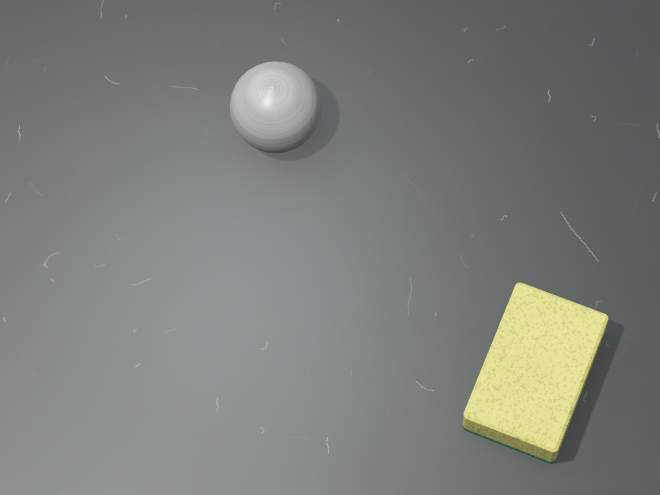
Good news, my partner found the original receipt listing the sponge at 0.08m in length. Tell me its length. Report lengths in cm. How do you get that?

Physical span = 8.0 cm (given)
There's nothing to calculate: the length is 8.0 cm.
